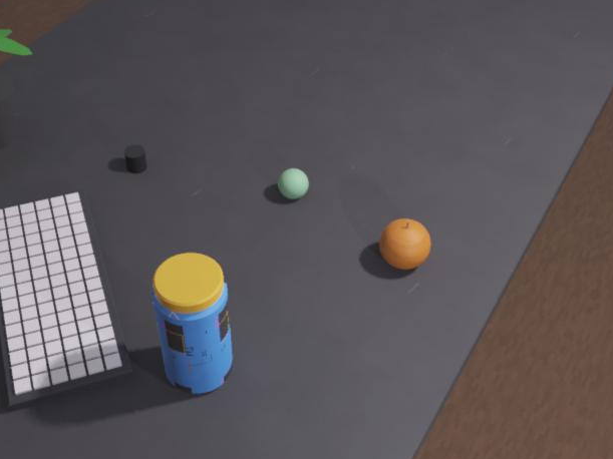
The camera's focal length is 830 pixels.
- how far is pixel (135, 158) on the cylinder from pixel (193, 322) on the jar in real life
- 38.2 cm.
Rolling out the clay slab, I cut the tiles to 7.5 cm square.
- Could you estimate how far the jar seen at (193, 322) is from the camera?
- 79.1 cm.
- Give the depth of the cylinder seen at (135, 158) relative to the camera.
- 110.5 cm.
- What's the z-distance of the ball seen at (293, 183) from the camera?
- 106.7 cm.
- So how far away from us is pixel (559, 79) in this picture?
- 129.2 cm.
